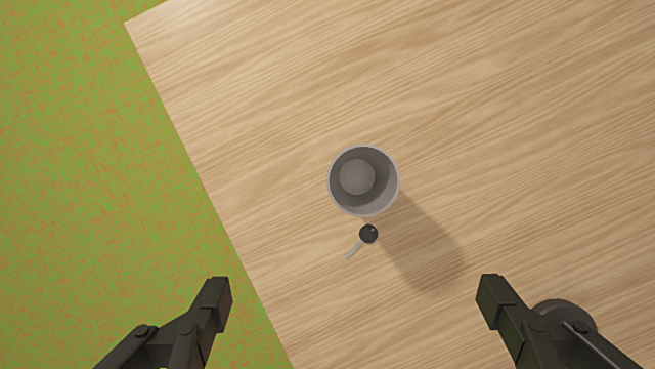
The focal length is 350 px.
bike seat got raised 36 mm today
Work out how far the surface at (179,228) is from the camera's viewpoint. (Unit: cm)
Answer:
113.4
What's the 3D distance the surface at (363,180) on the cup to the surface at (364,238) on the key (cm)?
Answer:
7.7
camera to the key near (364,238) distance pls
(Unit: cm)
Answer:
47
